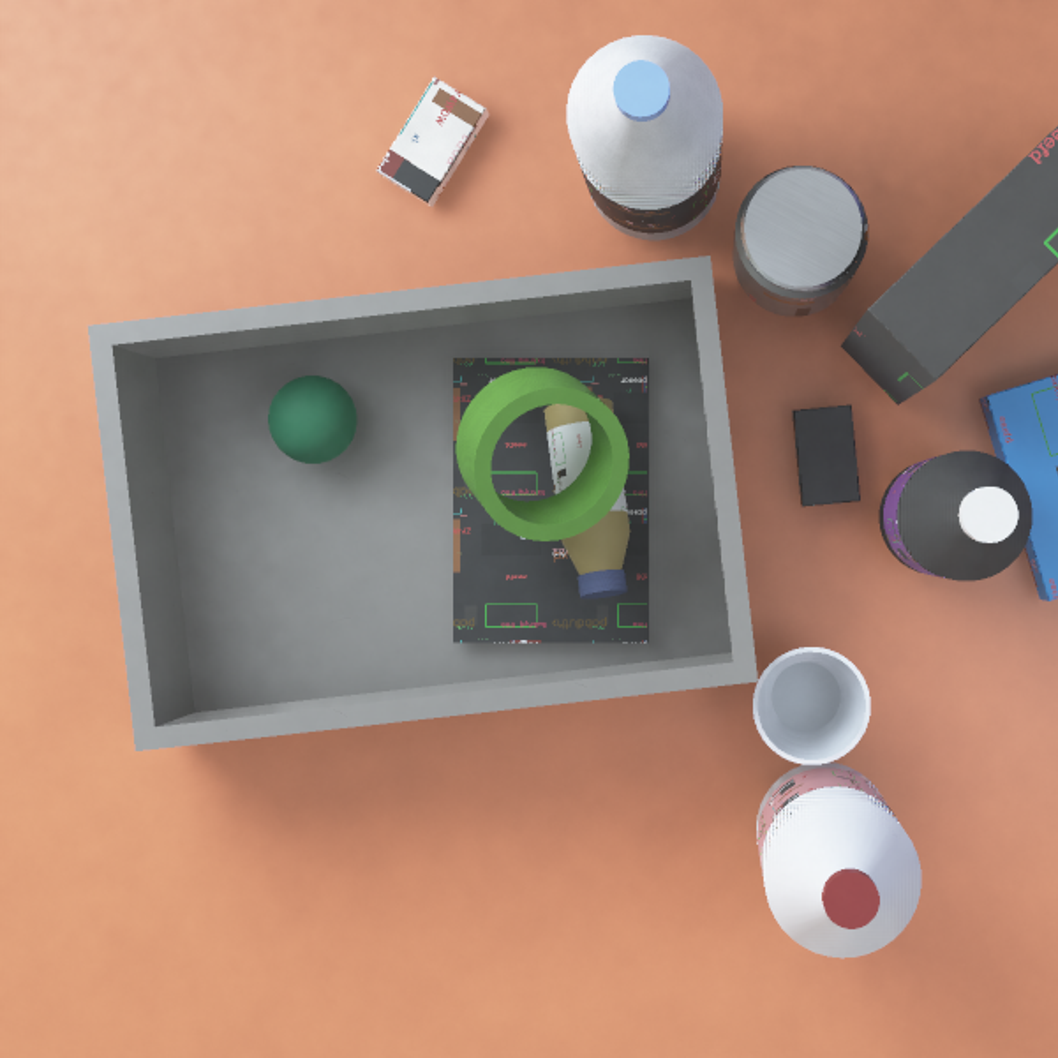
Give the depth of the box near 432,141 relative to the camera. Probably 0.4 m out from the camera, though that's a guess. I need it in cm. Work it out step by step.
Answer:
Real size ≈ 7.3 cm
Opposite edges: (403, 190), (462, 93)
Size in pixels = √((462 - 403)² + (190 - 93)²) = 114 px
Focal length ≈ 2460 px
Distance = focal length · real size / size in pixels = 2460 · 7.3 / 114 = 157.5 cm
